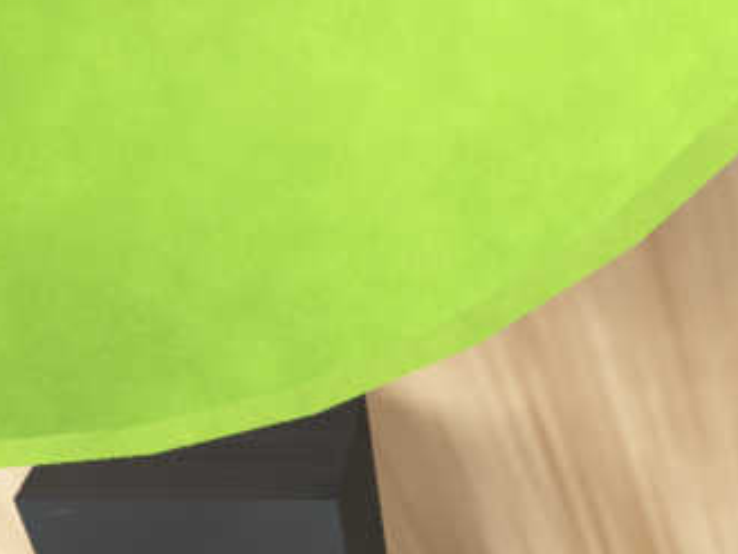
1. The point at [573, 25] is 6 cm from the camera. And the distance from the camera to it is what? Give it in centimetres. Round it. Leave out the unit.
6
